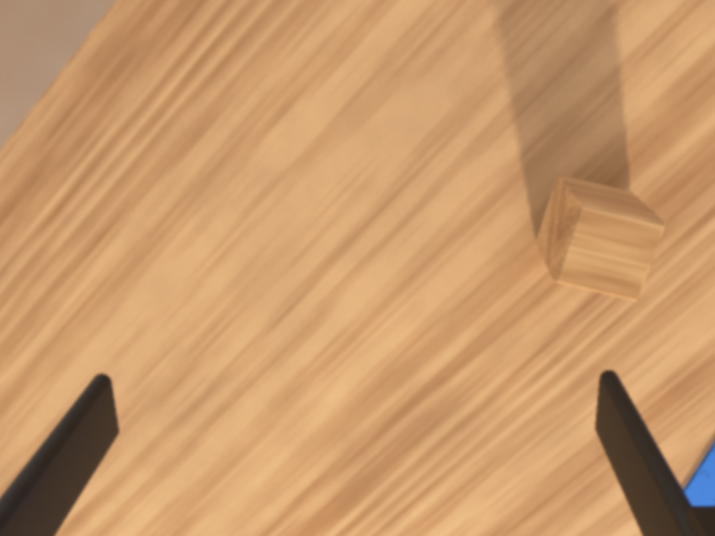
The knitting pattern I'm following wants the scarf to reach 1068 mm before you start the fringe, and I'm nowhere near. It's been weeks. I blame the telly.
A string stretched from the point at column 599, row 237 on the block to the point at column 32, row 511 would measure 208 mm.
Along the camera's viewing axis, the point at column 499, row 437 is 362 mm out.
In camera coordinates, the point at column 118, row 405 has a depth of 372 mm.
